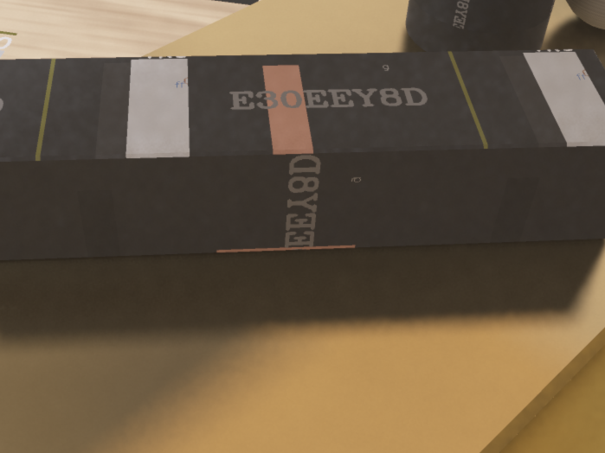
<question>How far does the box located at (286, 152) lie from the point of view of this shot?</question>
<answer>233 millimetres</answer>
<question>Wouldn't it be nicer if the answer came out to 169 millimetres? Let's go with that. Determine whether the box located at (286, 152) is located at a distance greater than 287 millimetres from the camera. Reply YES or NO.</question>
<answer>NO</answer>
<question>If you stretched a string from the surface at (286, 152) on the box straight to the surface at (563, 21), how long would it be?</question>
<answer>176 millimetres</answer>
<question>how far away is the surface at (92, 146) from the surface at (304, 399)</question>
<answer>84 millimetres</answer>
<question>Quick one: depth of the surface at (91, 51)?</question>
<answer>353 millimetres</answer>
